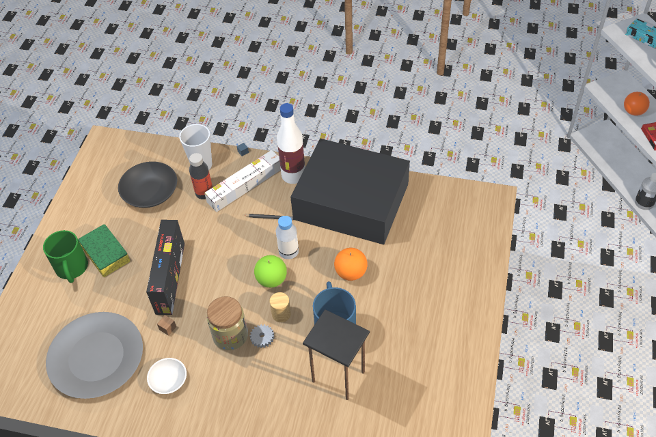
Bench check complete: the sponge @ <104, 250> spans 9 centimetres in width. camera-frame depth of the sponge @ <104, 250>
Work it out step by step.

True size: about 9.0 cm (your figure)
Opposite edges: (90, 260), (117, 240)
Size in pixels = sqrt((117 - 90)^2 + (260 - 240)^2) = 34 px
Focal length: about 810 px
Depth = focal length * true size / size in pixels = 810 * 9.0 / 34 = 214.4 cm
